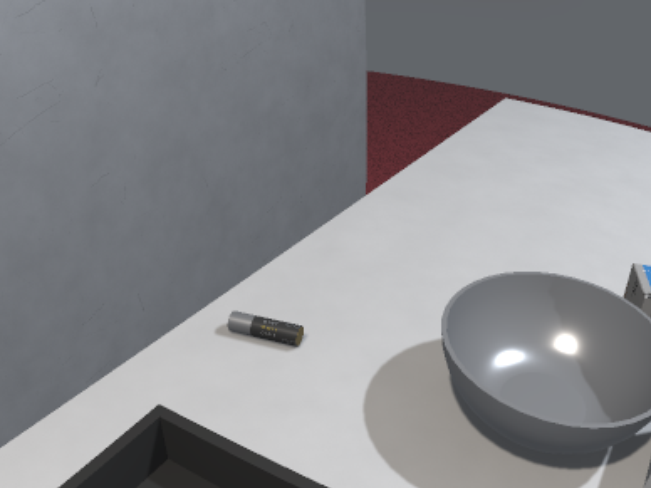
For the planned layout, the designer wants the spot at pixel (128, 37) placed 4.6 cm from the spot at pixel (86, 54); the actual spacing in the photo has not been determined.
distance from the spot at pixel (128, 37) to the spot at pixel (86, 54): 6.1 cm
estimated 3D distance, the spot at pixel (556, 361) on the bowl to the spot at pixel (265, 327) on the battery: 19.3 cm
